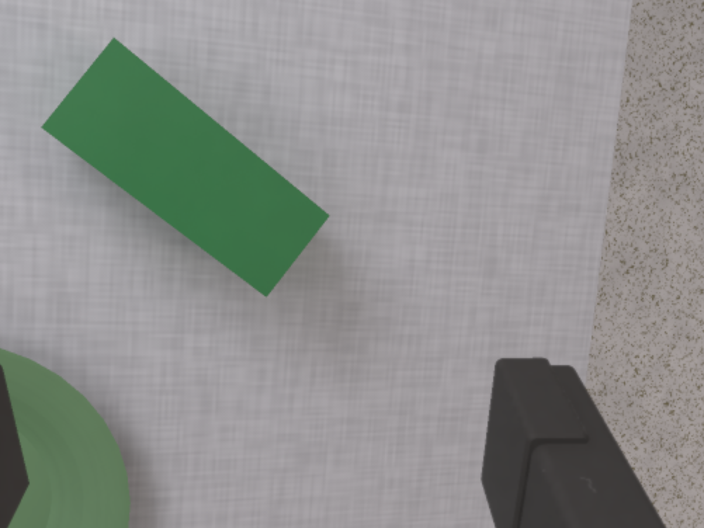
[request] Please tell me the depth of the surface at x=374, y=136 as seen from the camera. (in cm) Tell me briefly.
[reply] 36.4 centimeters or so.
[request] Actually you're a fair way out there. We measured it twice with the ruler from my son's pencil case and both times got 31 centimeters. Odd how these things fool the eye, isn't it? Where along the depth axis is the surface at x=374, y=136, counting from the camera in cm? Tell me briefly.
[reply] The camera is 31 centimeters from the surface at x=374, y=136.
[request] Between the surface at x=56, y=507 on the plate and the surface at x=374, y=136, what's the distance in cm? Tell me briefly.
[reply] It comes to 20.3 centimeters.
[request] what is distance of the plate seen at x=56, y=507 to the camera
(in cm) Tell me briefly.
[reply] It's 28.8 centimeters away.
